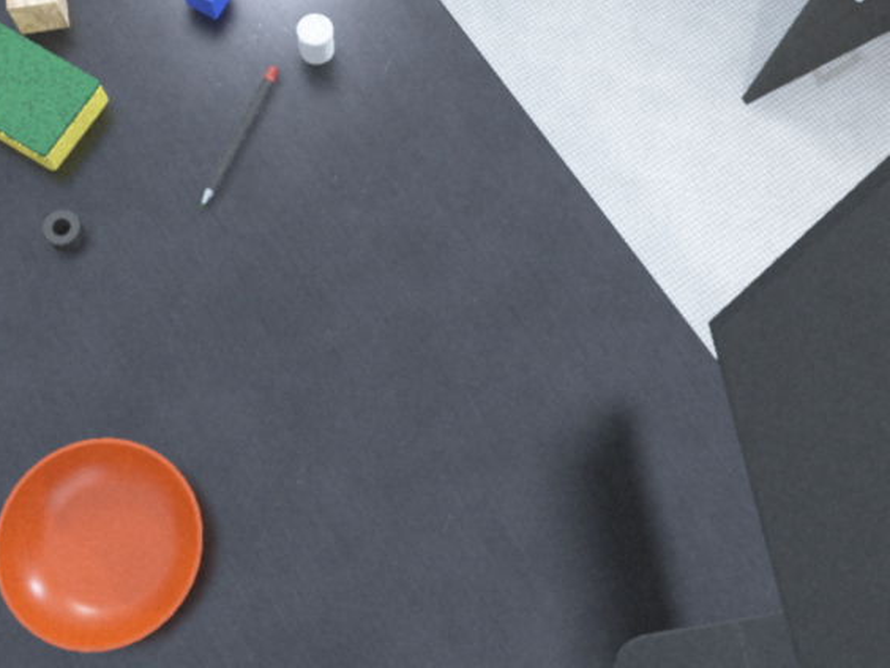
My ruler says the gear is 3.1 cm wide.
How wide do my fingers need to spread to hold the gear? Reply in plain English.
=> 3.1 cm
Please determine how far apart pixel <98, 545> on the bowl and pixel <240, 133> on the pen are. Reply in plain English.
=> It comes to 32.7 cm.
